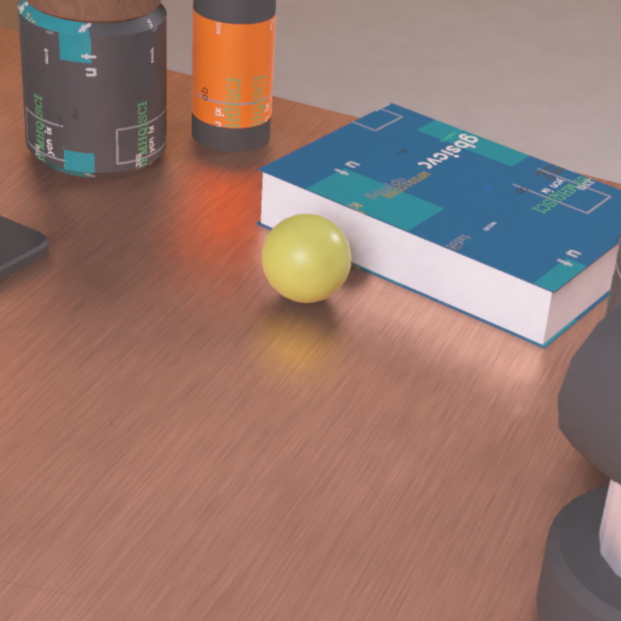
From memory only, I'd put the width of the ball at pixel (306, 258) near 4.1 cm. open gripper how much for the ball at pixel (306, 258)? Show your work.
Depth ≈ 70.6 cm
Edges: (274, 226), (337, 289)
Size in pixels = sqrt((337 - 274)^2 + (289 - 226)^2) = 89 px
Focal length ≈ 1490 px
Actual size = depth * size in pixels / focal length = 70.6 * 89 / 1490 = 4.2 cm
